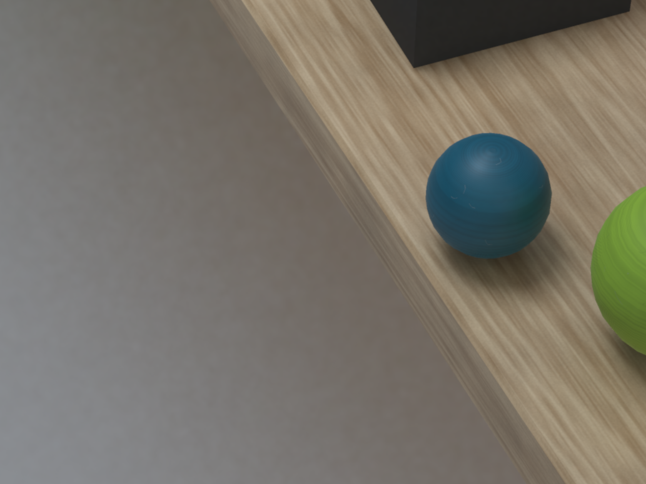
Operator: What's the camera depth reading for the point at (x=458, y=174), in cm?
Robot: Around 74.2 centimetres
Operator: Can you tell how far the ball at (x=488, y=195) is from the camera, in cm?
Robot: Around 73.8 centimetres
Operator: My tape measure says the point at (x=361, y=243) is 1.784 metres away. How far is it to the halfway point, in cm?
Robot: 89.2 centimetres
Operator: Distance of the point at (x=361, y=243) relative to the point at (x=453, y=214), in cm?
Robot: Around 96.9 centimetres
